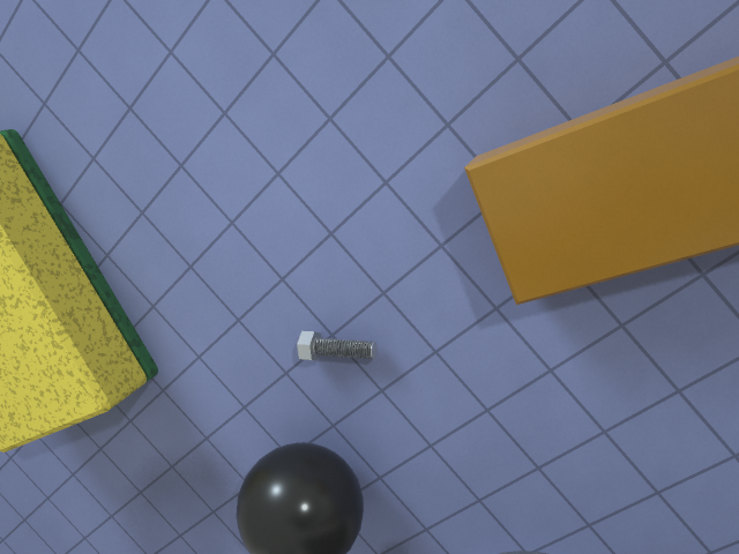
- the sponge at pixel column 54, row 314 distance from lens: 8.4 inches
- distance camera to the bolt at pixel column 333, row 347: 8.2 inches
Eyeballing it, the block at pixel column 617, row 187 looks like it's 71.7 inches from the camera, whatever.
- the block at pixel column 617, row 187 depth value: 5.9 inches
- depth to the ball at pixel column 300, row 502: 7.7 inches
